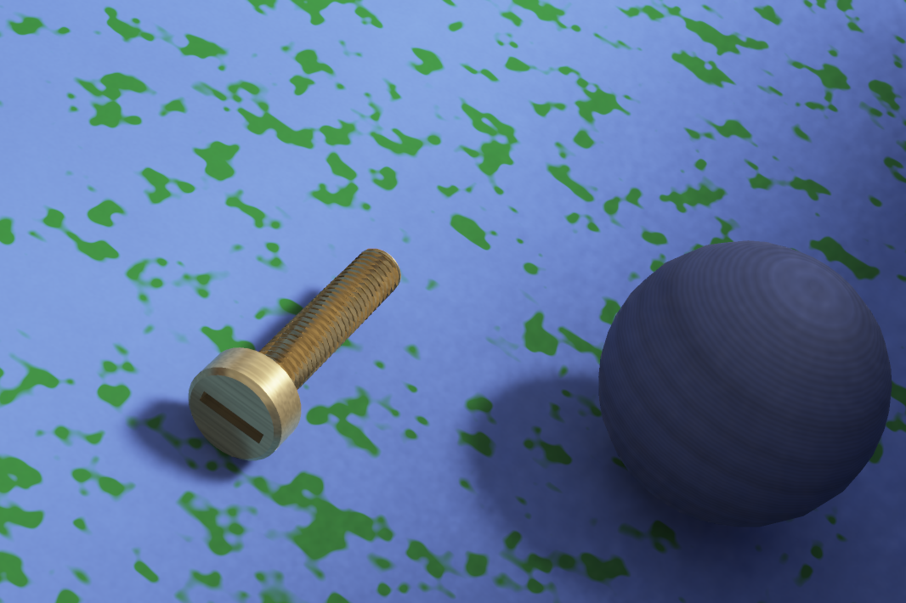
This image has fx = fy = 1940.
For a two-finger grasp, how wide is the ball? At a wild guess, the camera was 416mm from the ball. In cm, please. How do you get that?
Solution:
Depth: about 28.3 cm
Edges: (598, 383), (891, 383)
Apparent size = 891 - 598 = 293 px
Physical size = depth * apparent size / focal length = 28.3 * 293 / 1940 = 4.3 cm
